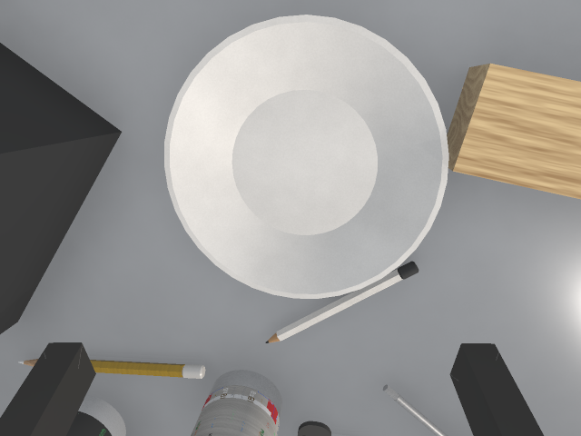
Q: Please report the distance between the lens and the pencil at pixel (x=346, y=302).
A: 23 cm.
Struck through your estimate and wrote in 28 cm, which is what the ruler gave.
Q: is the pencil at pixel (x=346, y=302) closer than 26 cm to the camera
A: no
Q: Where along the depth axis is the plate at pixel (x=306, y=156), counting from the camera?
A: 25 cm.
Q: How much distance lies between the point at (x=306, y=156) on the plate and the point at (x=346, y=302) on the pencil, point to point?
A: 11 cm
